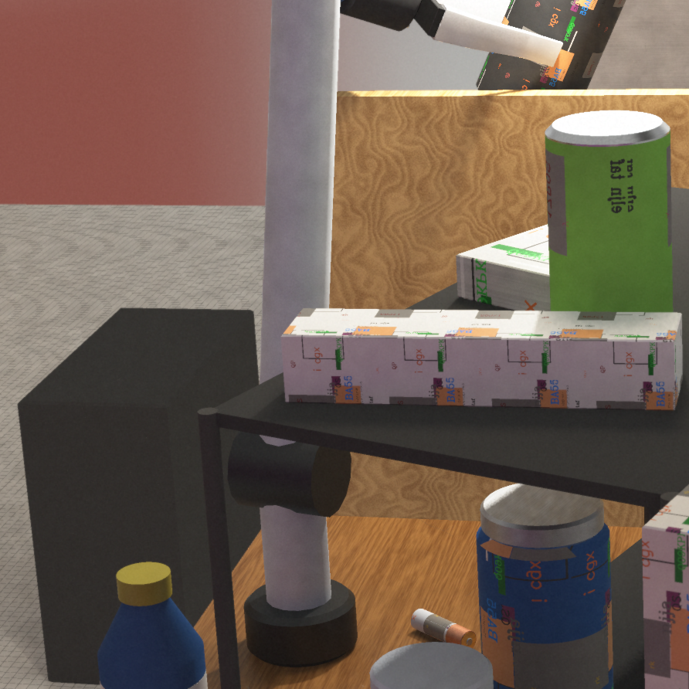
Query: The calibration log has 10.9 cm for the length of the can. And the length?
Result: 10.9 cm.
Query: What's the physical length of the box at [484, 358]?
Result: Around 20.3 cm.
